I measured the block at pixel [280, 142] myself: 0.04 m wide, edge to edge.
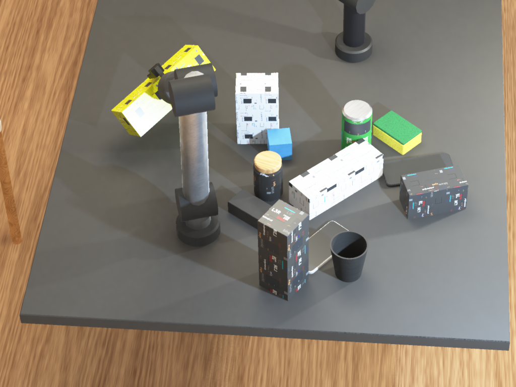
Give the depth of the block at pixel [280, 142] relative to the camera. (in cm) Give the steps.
Actual size = 4.0 cm (from the question)
Edges: (267, 145), (291, 143)
Size in the image = sqrt((291 - 267)^2 + (145 - 143)^2) = 24 px
Focal length: about 1600 px
Distance = focal length * actual size / size in the image = 1600 * 4.0 / 24 = 266.7 cm
